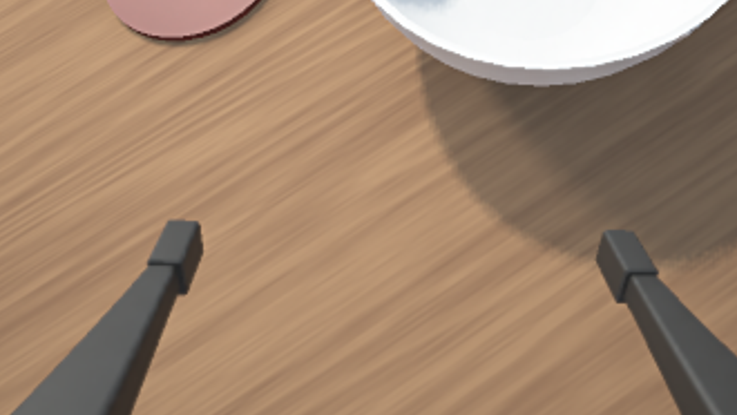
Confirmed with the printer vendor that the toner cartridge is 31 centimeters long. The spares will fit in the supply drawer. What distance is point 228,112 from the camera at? 27.9 centimeters.
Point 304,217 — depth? 25.9 centimeters.
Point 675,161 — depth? 23.9 centimeters.
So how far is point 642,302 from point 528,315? 10.6 centimeters.
